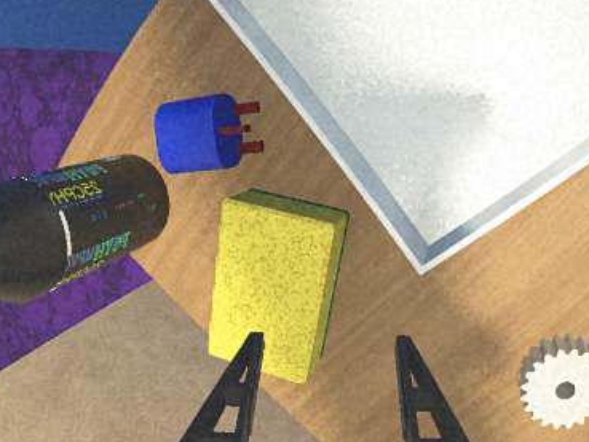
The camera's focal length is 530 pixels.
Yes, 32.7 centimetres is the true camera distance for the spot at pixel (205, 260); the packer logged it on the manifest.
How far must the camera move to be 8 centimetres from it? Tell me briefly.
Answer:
It works out to 24.7 centimetres.
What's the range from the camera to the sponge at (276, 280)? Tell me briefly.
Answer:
It's 27.3 centimetres away.
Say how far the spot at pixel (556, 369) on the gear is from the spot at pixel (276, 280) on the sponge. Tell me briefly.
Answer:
15.7 centimetres
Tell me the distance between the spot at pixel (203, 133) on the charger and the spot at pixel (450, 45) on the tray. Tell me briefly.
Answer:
13.4 centimetres
